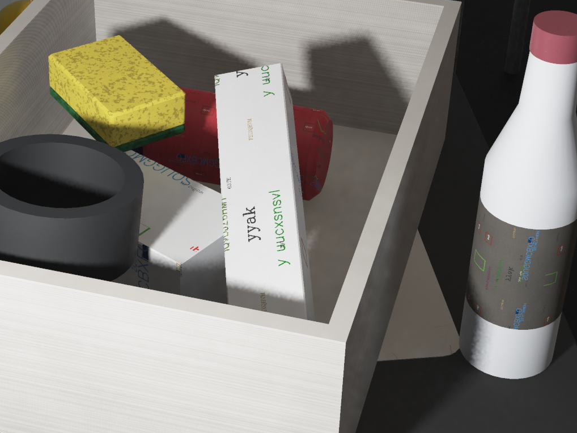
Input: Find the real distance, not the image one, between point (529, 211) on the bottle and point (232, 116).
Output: 7.7in or so.
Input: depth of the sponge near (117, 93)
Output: Looks like 34in.
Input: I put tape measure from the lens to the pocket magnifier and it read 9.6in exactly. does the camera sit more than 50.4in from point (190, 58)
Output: No.
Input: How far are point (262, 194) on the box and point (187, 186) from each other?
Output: Around 3.1in.
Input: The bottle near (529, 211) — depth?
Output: Maybe 29.3in.
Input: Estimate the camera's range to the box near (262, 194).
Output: Depth: 30.6in.
